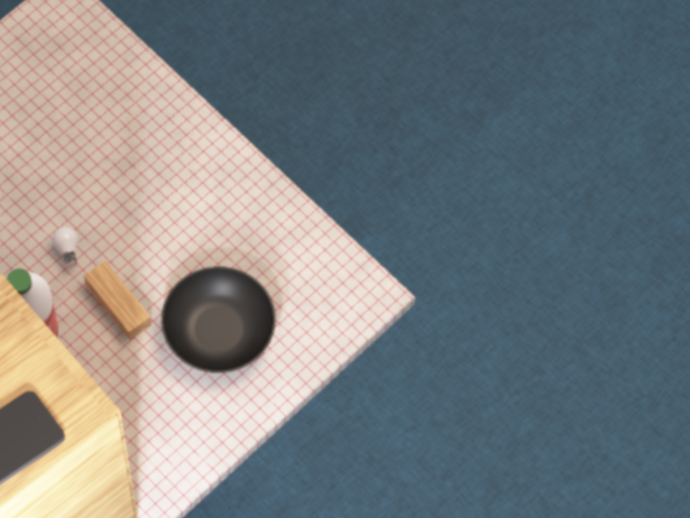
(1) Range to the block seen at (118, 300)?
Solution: Close to 2.77 m.
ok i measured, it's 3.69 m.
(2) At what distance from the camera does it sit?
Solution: The stated value is 3.69 m.
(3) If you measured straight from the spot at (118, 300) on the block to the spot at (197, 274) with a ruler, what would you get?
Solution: 0.14 m
